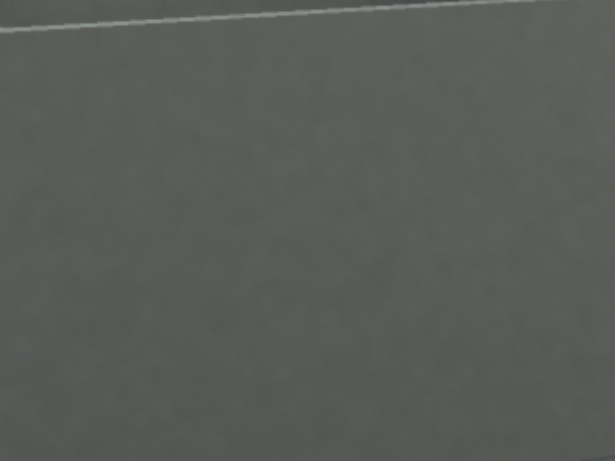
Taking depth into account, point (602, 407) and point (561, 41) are 9.7 cm apart.
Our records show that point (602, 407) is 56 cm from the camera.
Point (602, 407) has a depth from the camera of 56 cm.
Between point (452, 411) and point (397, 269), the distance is 4.3 cm.
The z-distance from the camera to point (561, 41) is 52.7 cm.
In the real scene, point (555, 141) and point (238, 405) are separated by 10.3 cm, point to point.
